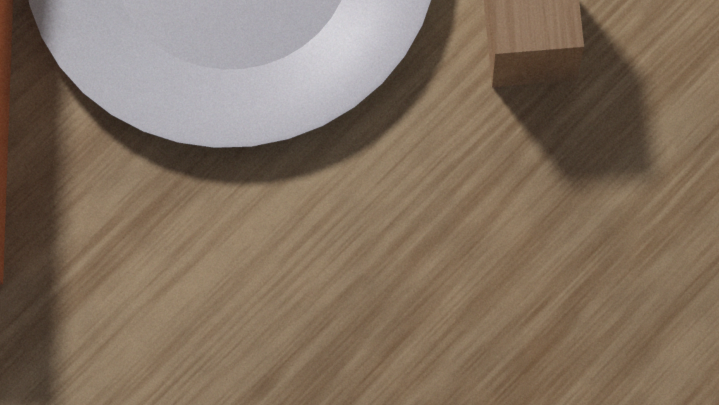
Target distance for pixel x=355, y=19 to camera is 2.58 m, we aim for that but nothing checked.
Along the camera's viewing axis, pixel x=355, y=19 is 1.53 m out.
